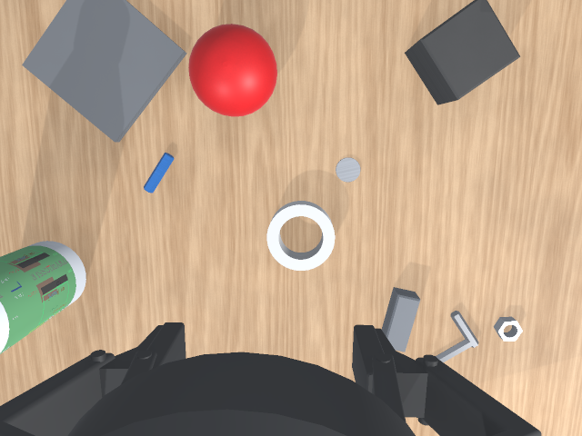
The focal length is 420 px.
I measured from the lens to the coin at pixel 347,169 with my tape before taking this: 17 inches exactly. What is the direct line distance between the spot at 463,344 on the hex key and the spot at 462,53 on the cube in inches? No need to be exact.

Approximately 12 inches

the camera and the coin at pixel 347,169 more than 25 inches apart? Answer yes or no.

No

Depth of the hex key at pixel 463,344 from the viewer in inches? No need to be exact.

Approximately 18 inches

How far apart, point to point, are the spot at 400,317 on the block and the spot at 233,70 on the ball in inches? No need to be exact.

Approximately 11 inches

